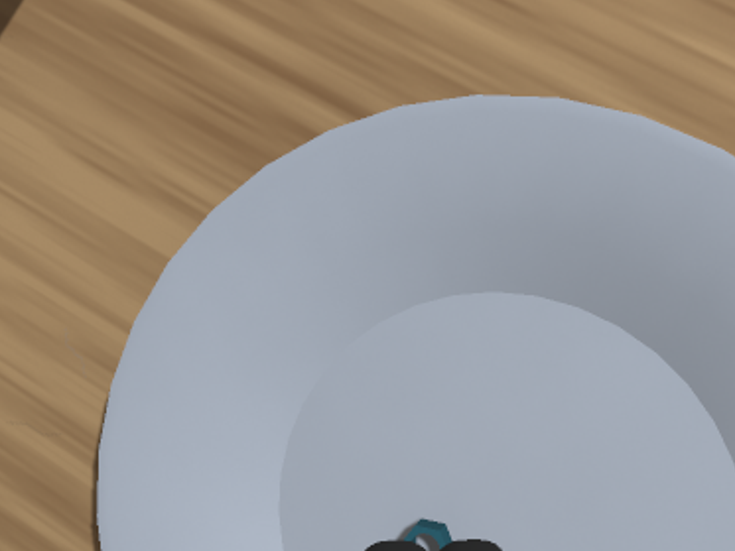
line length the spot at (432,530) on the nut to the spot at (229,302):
6.6cm
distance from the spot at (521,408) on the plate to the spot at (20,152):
14cm
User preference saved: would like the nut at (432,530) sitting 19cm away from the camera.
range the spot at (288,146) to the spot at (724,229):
9.7cm
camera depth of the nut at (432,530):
20cm
